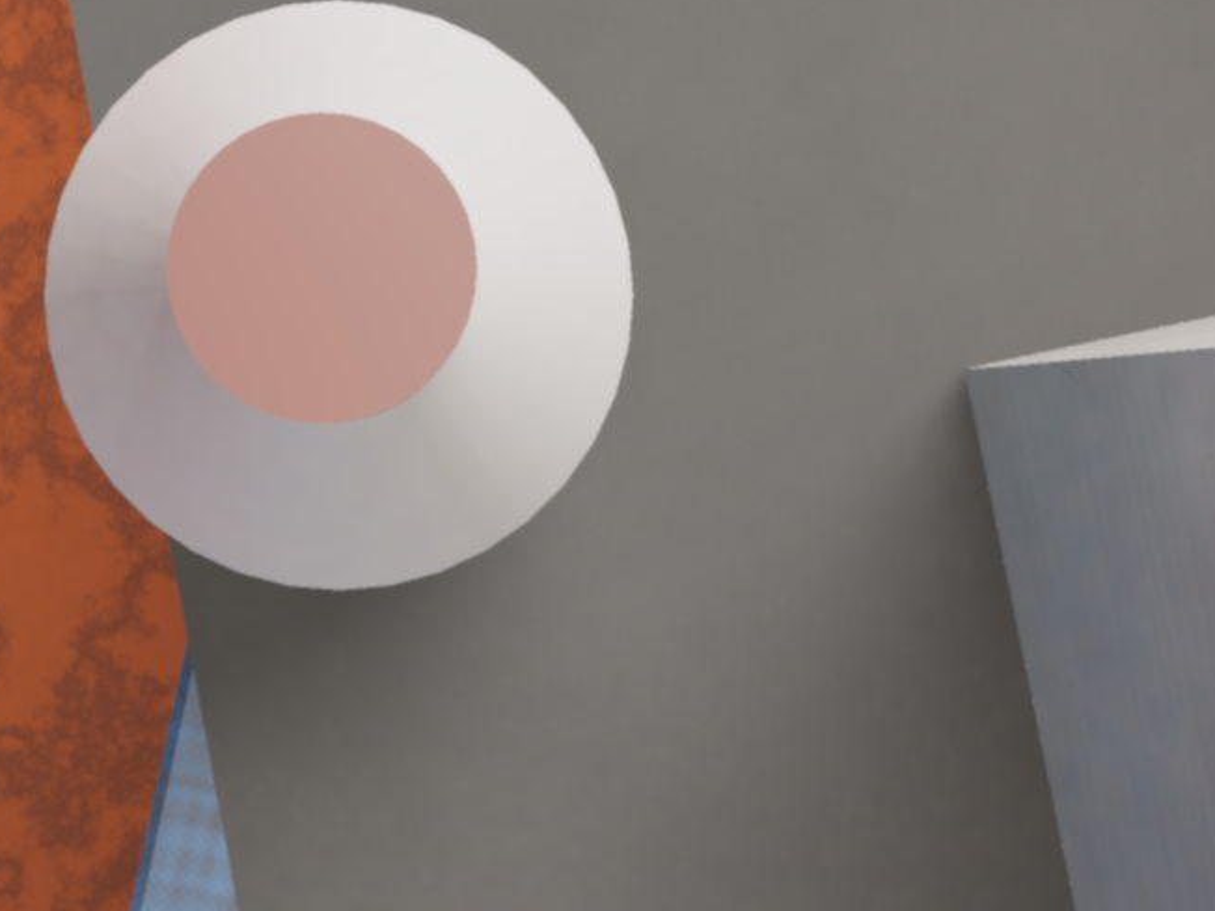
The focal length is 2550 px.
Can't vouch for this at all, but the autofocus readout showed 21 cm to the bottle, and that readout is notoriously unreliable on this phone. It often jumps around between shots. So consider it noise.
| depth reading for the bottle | 25 cm |
